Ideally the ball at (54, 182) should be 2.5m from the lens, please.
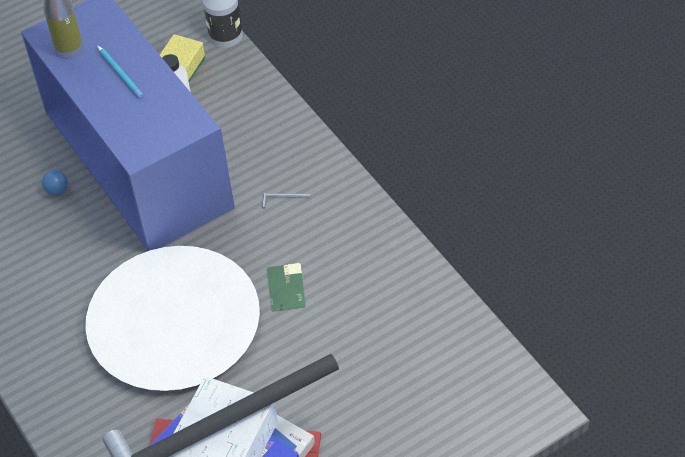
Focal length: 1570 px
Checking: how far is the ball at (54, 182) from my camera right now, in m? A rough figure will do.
~2.6m

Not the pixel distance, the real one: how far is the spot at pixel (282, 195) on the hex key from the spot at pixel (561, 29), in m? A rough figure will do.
~1.6m

